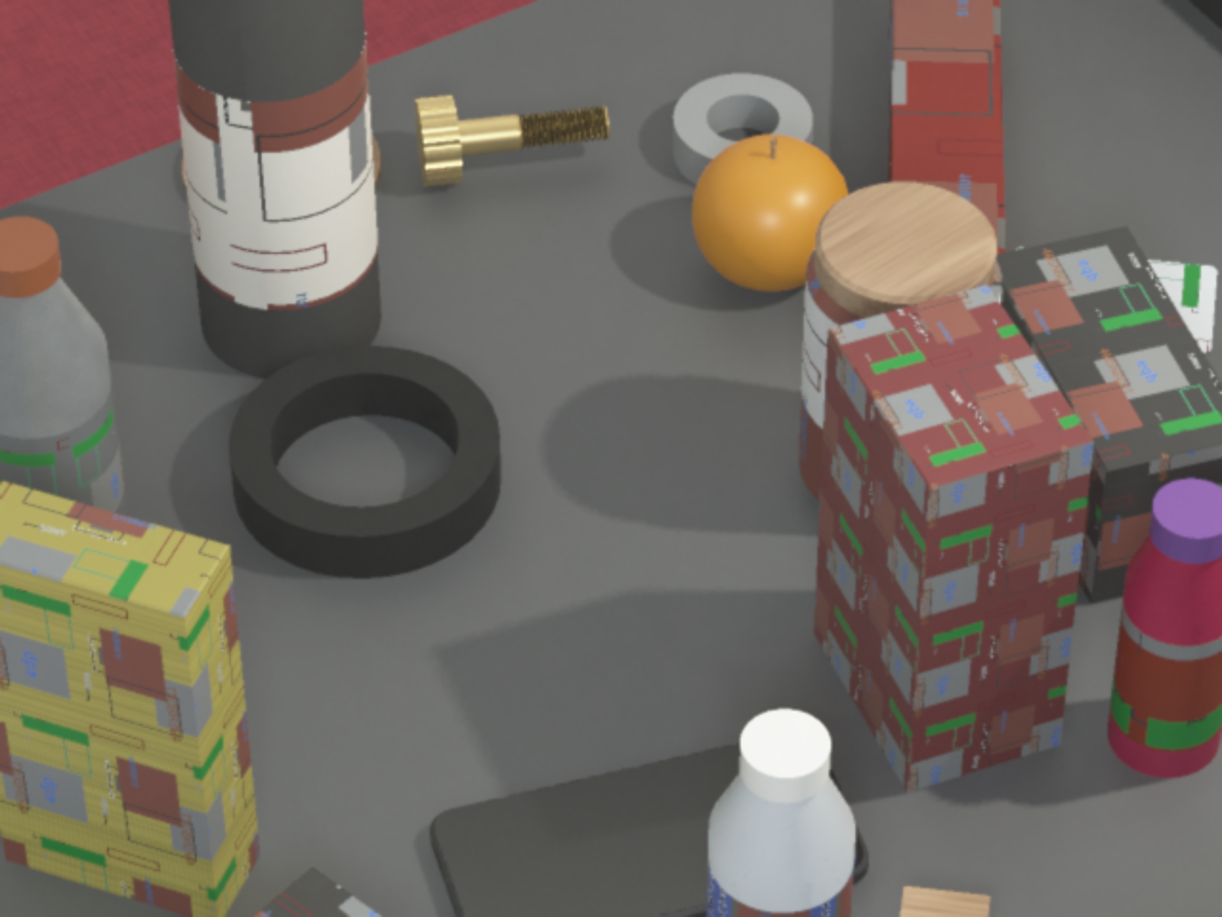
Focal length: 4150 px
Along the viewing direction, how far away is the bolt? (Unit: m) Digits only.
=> 1.79
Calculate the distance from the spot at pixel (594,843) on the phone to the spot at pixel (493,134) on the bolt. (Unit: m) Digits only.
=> 0.39
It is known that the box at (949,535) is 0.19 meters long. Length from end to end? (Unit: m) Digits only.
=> 0.19
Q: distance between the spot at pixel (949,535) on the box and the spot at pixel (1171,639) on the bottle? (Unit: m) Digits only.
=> 0.1
